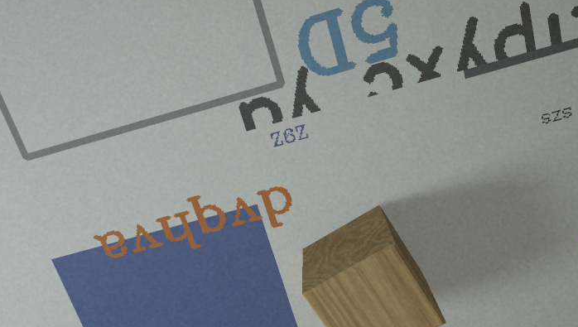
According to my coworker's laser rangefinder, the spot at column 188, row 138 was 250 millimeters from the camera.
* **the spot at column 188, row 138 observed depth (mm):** 250
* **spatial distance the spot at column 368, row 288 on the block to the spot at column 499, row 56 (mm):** 128
